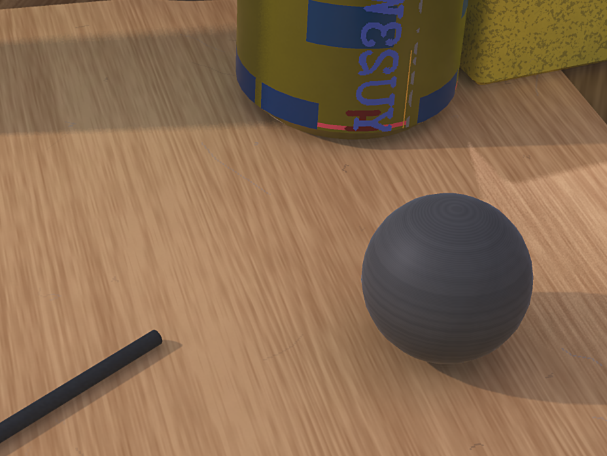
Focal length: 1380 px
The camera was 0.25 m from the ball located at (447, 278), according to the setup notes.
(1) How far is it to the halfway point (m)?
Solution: 0.125 metres
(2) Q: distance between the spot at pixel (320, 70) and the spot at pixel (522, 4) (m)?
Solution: ~0.061 metres
